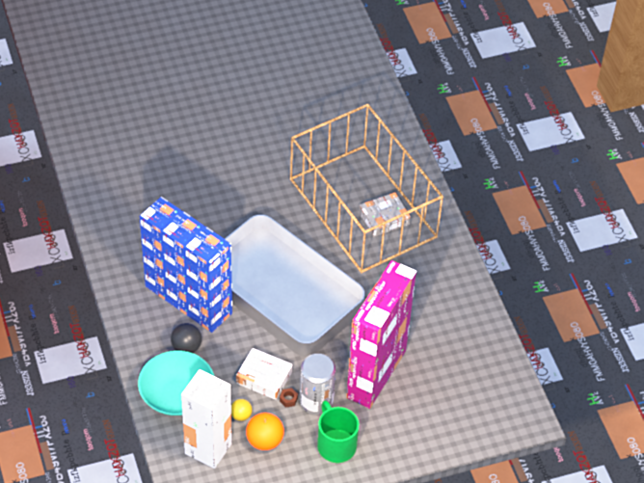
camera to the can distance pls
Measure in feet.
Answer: About 11 ft
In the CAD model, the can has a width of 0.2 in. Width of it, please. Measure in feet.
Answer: That 0.2 in doesn't fit this picture. I'd estimate 0.2 ft.
